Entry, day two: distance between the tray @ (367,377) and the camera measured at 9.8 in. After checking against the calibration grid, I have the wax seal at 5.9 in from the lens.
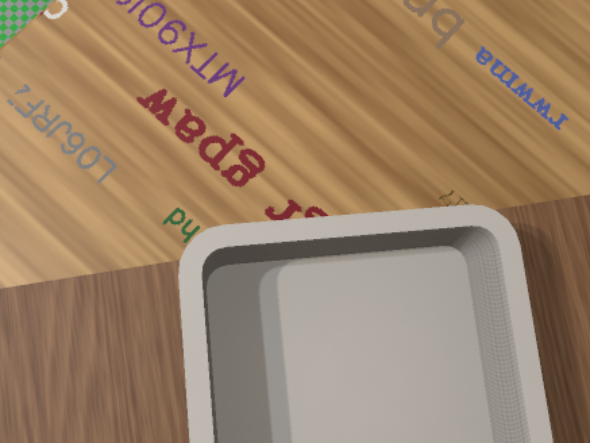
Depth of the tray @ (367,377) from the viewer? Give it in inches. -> It's 9.8 in away.
